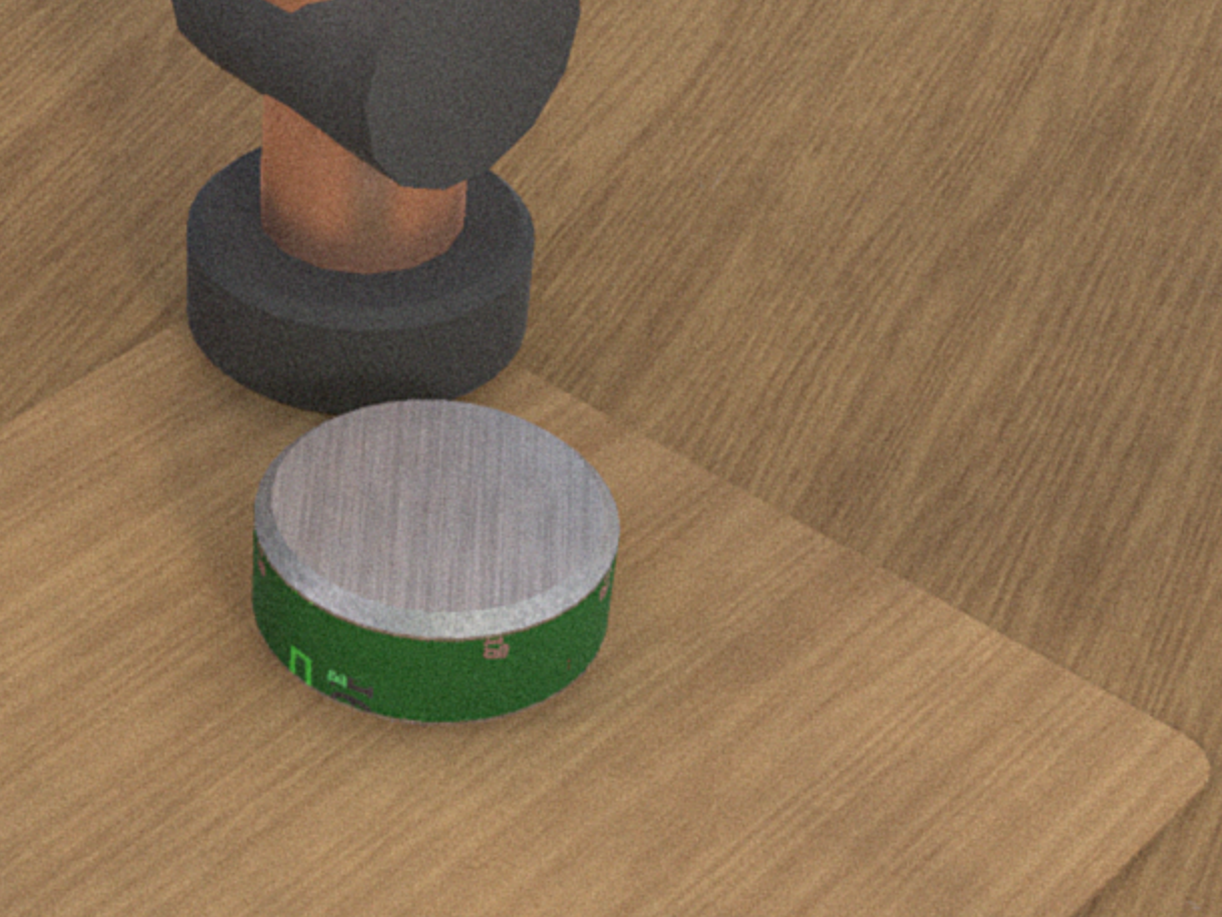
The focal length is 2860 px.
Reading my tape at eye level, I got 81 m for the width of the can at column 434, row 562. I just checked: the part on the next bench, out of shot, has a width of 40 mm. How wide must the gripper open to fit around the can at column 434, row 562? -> I think there's been a mix-up: it looks like 81 mm, not 81 m.
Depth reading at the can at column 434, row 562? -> around 646 mm
